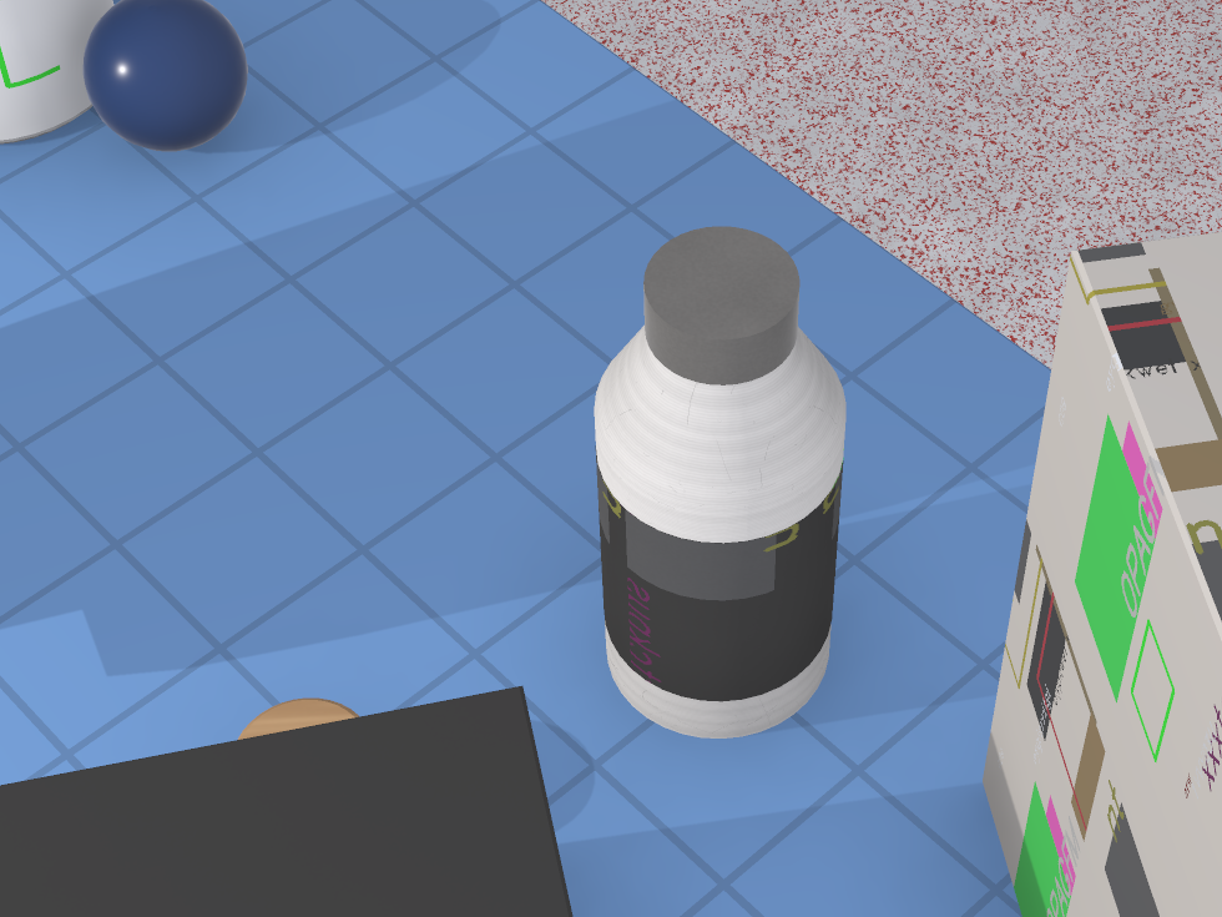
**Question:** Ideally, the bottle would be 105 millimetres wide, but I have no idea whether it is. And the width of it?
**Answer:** 50 millimetres

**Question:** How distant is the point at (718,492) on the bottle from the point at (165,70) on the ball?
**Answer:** 235 millimetres

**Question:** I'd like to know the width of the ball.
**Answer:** 42 millimetres

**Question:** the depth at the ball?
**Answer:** 625 millimetres

